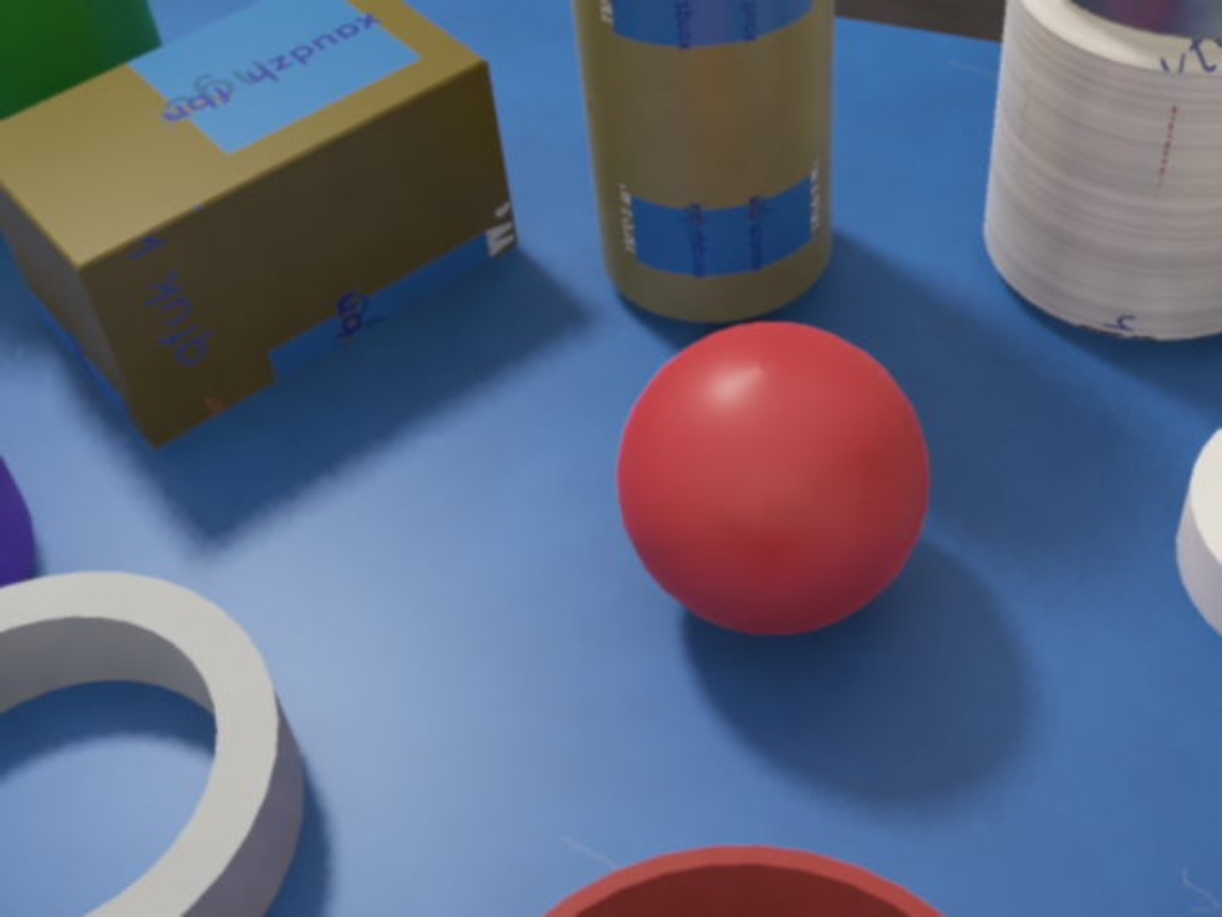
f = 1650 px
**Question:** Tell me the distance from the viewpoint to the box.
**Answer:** 39.9 cm.

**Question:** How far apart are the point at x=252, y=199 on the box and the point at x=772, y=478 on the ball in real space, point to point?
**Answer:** 15.6 cm.

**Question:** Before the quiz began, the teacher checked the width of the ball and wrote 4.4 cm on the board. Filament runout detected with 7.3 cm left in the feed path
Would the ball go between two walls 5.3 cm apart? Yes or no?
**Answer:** Yes.

